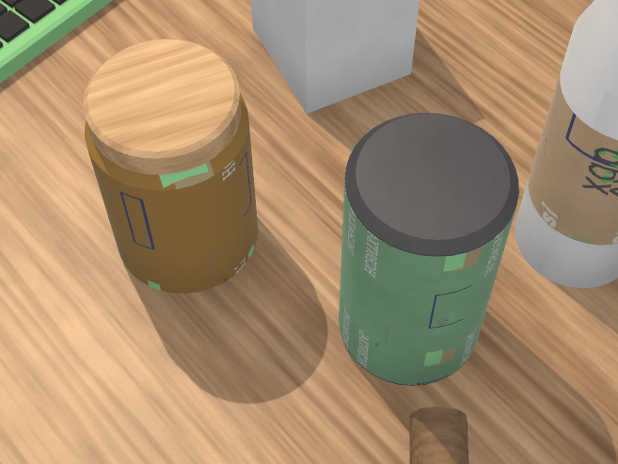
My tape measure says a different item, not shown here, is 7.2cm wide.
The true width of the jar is 6.7cm.
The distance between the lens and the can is 36.3cm.
